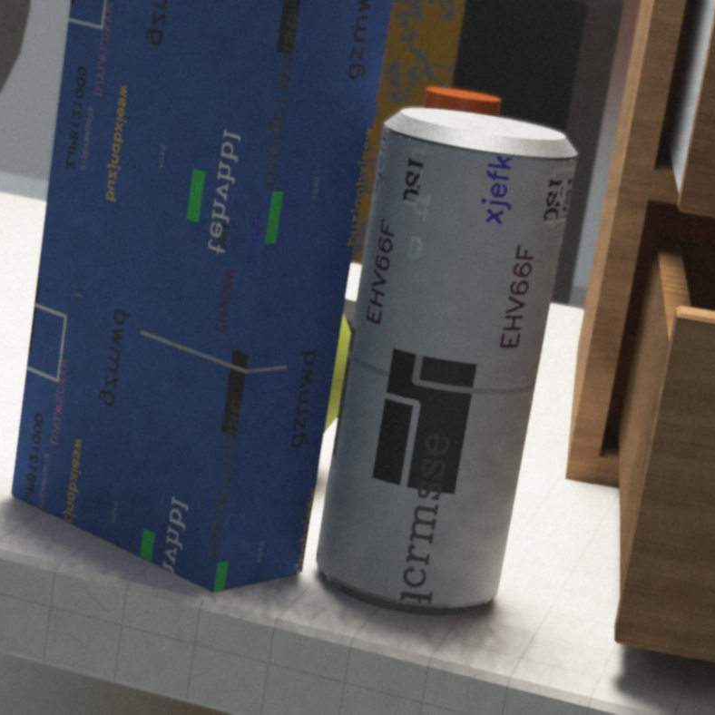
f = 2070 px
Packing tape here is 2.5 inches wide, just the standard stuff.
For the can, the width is 2 inches.
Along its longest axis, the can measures 5.4 inches.
